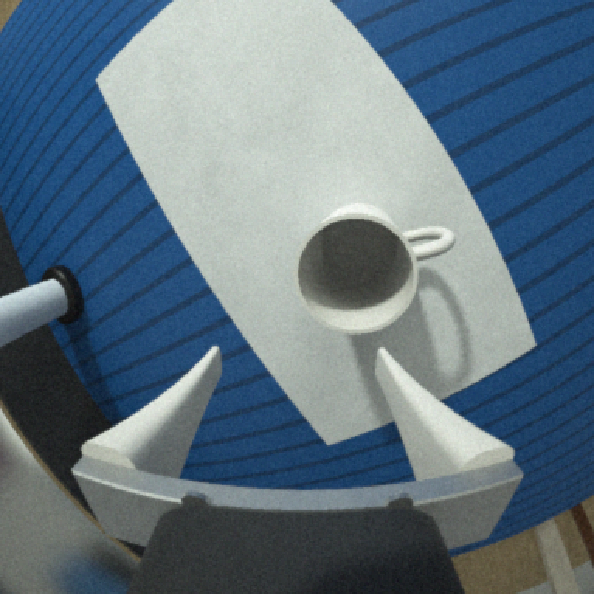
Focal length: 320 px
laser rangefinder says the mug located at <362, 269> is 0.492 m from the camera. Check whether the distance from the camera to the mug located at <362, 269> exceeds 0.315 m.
Yes
